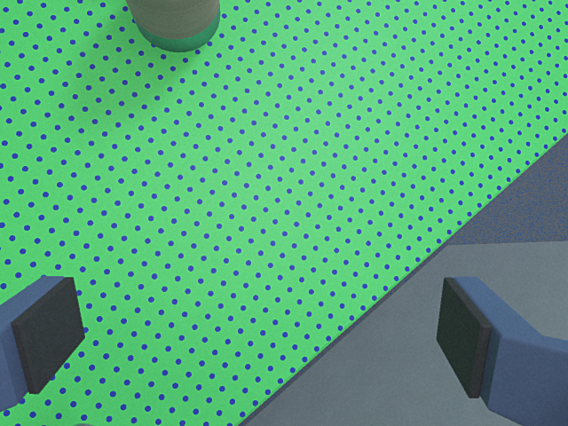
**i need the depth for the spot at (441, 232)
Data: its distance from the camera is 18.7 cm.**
18.7 cm.

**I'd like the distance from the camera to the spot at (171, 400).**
Around 16.4 cm.

